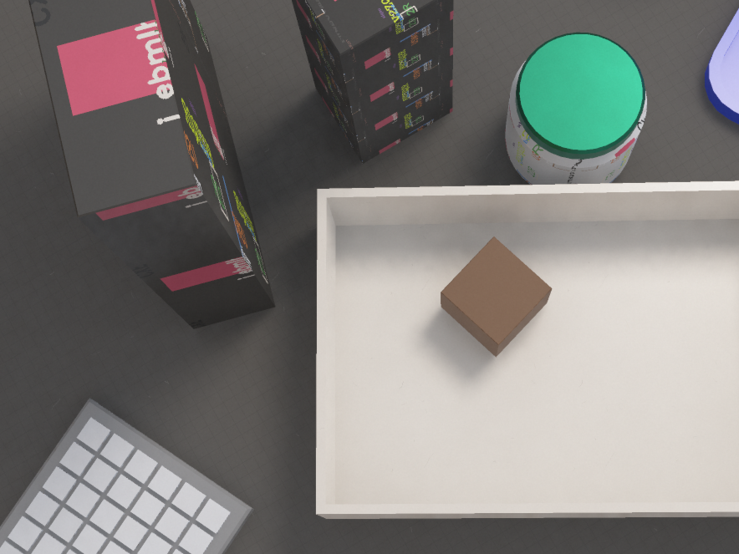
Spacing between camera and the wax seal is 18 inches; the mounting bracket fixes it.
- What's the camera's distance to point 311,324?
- About 36.6 inches from the camera.
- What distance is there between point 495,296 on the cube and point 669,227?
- My estimate is 5.5 inches.
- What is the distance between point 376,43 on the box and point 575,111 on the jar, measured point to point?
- About 6 inches, straight-line.
